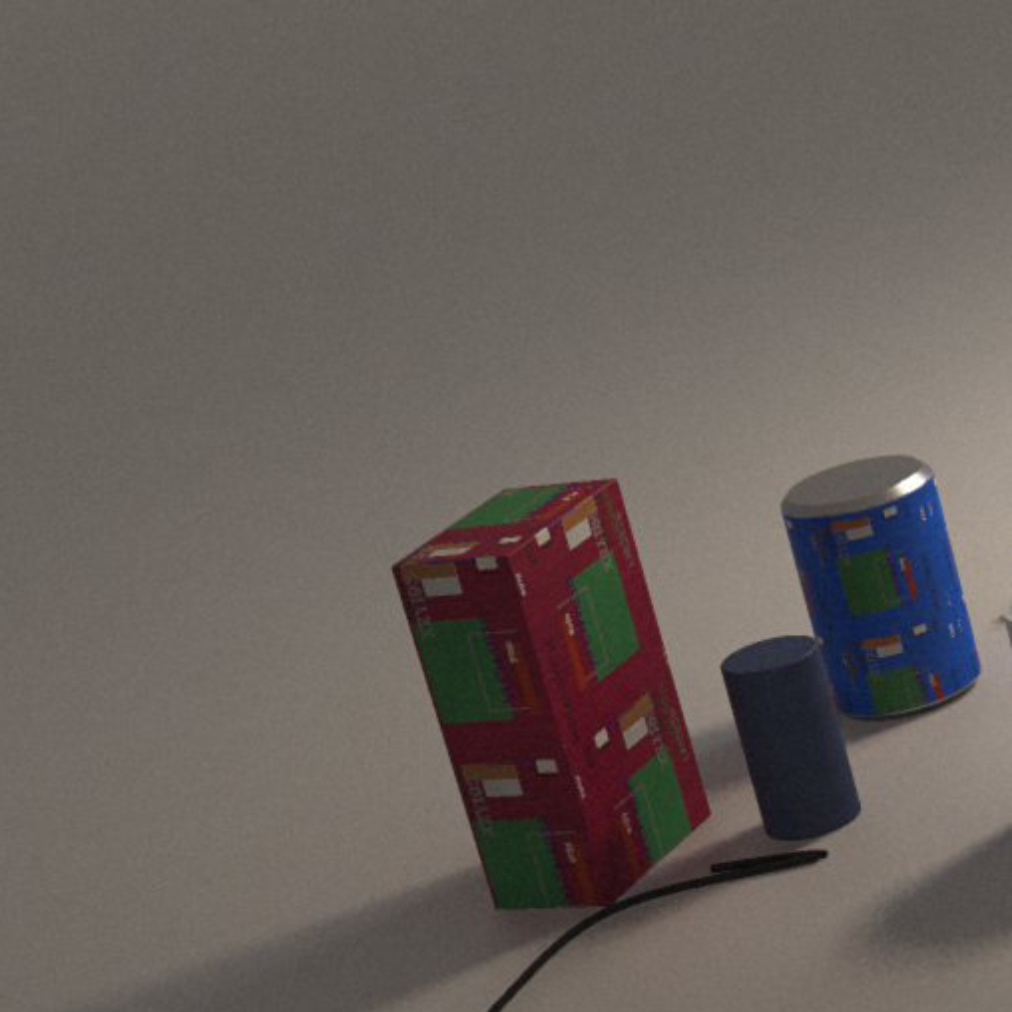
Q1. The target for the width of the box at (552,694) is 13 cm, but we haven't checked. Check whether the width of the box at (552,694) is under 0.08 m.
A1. No

